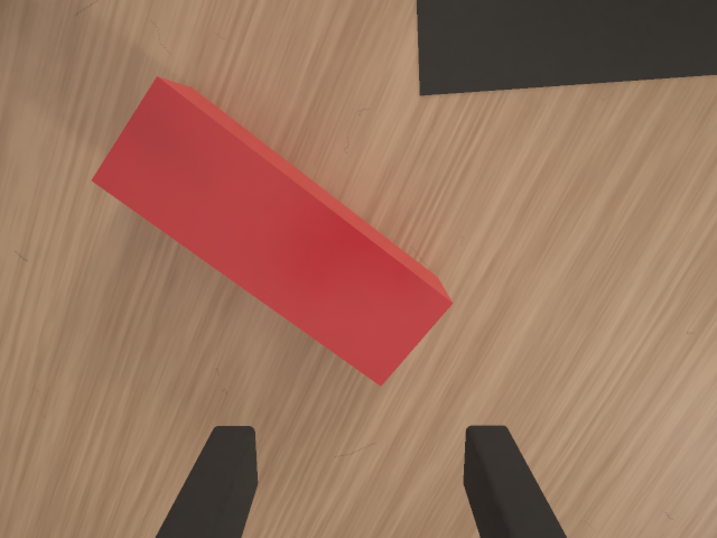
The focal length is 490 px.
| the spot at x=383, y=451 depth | 23cm |
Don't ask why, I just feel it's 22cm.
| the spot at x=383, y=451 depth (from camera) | 23cm |
